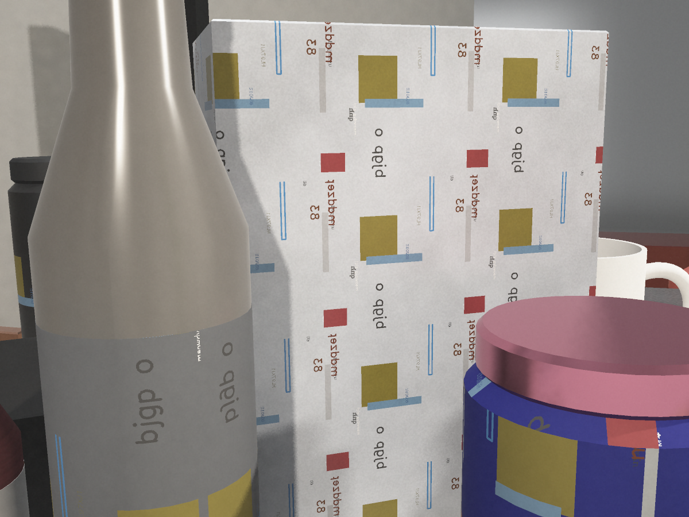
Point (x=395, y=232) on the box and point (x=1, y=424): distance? 14.7 centimeters.
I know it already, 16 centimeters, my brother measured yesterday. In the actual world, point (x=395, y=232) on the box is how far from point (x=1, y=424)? 16 centimeters.
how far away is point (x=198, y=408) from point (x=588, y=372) 11.1 centimeters.
